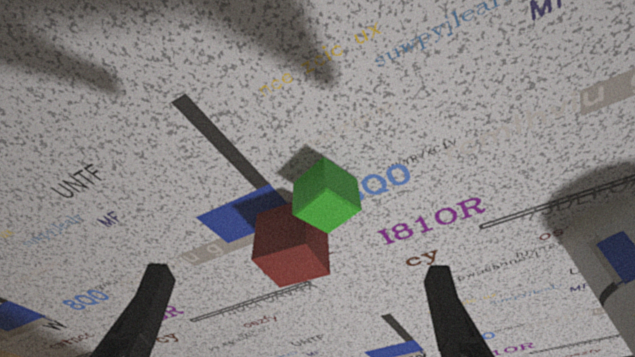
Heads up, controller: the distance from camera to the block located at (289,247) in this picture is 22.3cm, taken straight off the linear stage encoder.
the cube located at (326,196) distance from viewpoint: 20.5cm
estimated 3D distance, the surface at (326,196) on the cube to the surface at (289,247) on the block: 4.4cm
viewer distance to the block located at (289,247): 22.3cm
